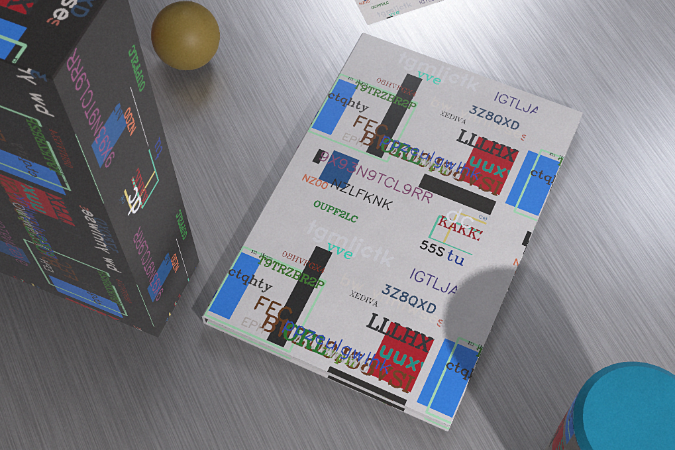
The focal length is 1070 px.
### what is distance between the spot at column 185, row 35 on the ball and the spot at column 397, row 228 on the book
19.9 centimetres

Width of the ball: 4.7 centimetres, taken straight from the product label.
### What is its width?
4.7 centimetres

